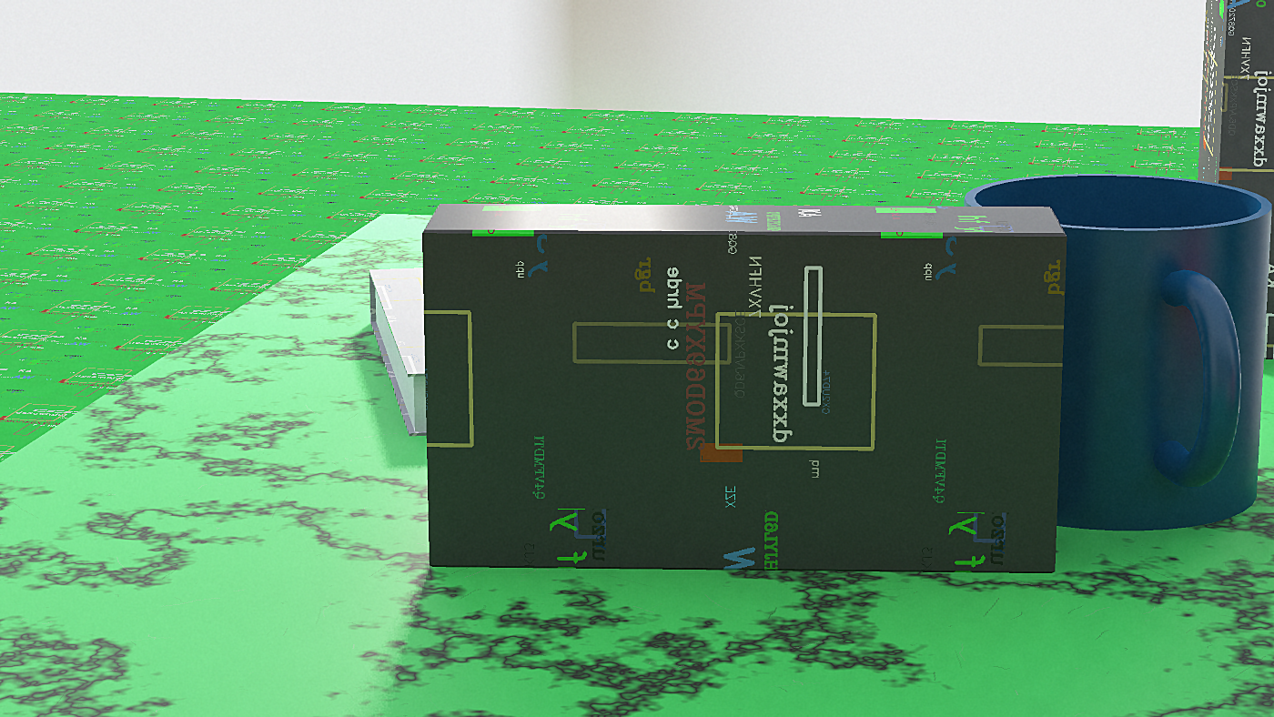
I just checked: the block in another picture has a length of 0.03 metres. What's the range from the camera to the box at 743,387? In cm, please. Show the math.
True size ≈ 10.0 cm
Opposite edges: (742, 570), (744, 206)
Size in the image = √((744 − 742)² + (570 − 206)²) = 364 px
Focal length ≈ 2780 px
Distance from the camera = focal length × true size / size in the image = 2780 × 10.0 / 364 = 76.4 cm
